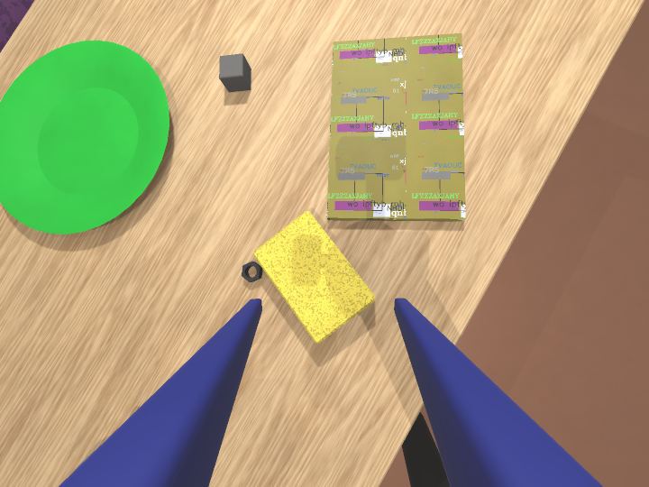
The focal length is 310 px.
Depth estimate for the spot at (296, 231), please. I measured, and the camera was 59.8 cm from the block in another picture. ~30.9 cm
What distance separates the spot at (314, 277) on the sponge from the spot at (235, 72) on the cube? ~24.1 cm
